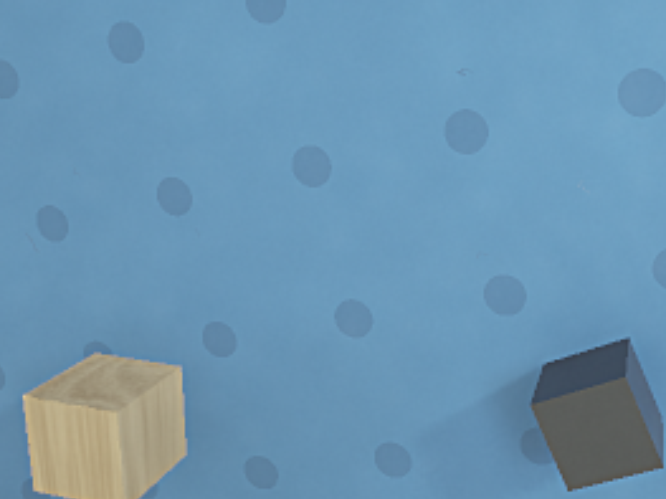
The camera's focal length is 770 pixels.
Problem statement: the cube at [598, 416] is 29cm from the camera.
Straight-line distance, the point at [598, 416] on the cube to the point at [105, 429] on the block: 22.2cm.
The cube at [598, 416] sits 29cm from the camera.
